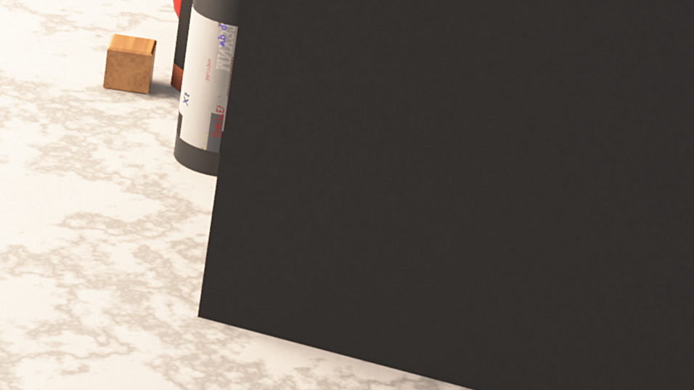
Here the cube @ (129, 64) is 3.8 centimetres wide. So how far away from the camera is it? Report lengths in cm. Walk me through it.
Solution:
Real size = 3.8 cm (from the question)
Opposite edges: (106, 60), (153, 67)
Size in pixels = √((153 − 106)² + (67 − 60)²) = 48 px
Focal length ≈ 1780 px
Depth = focal length × real size / size in pixels = 1780 × 3.8 / 48 = 140.9 cm
